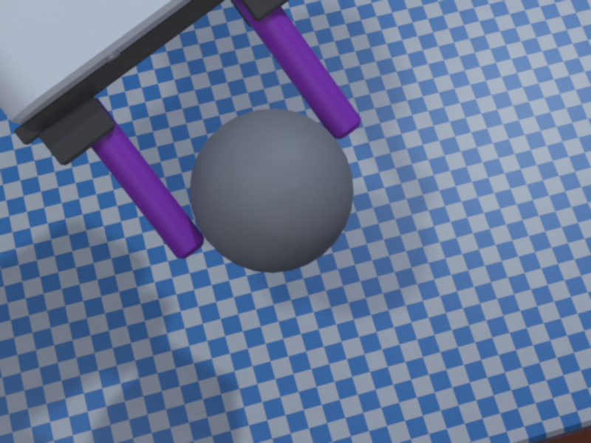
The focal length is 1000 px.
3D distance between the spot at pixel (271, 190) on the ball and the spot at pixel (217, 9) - 21.5 centimeters
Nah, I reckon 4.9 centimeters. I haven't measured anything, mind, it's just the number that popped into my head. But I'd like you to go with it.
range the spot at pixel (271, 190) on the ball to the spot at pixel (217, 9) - 21.5 centimeters
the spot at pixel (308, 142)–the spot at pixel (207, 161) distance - 3.4 centimeters
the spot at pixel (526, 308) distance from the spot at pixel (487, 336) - 2.2 centimeters
